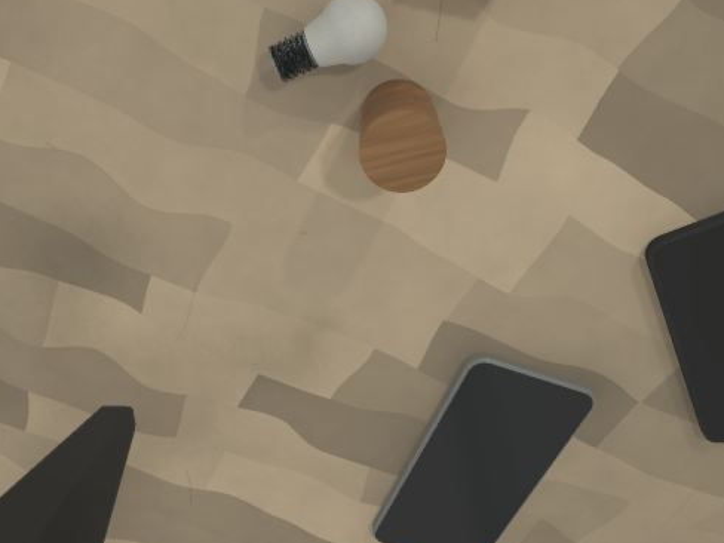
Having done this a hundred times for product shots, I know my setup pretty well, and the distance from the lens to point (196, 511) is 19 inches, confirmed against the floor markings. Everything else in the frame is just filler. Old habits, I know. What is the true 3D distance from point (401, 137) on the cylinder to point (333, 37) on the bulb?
Around 2.1 inches

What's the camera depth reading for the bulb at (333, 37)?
Around 11.2 inches

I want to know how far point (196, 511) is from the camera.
19 inches

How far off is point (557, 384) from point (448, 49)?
Around 8.4 inches

